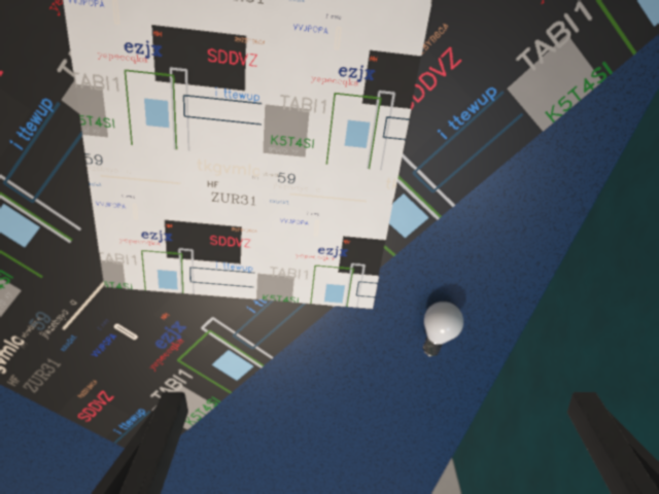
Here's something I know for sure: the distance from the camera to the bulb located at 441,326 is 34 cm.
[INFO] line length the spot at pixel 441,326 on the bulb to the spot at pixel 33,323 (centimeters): 29
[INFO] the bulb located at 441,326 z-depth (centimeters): 34
